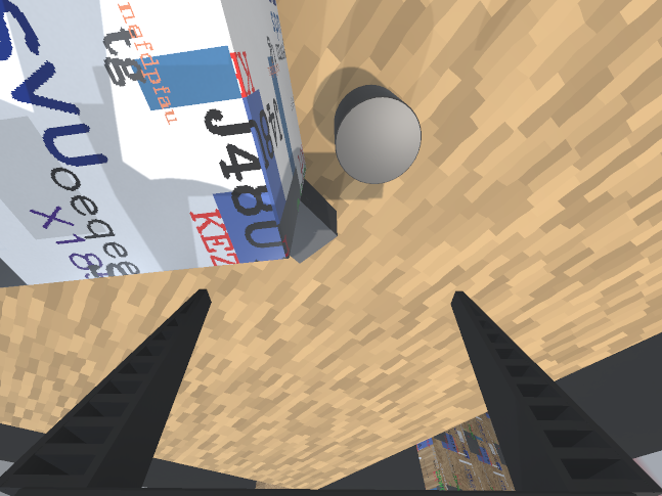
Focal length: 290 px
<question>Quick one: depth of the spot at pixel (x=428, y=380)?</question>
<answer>29.9 cm</answer>
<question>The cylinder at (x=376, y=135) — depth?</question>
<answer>11.8 cm</answer>
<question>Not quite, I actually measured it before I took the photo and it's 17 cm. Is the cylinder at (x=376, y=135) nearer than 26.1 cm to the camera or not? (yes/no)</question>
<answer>yes</answer>
